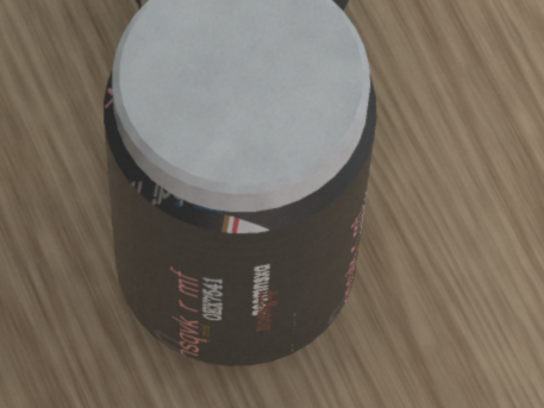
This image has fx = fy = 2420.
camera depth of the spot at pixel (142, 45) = 65.1 cm.
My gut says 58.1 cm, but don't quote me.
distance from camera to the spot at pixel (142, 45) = 65.1 cm.
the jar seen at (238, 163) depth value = 63.7 cm.
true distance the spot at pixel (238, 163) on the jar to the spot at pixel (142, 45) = 4.4 cm.
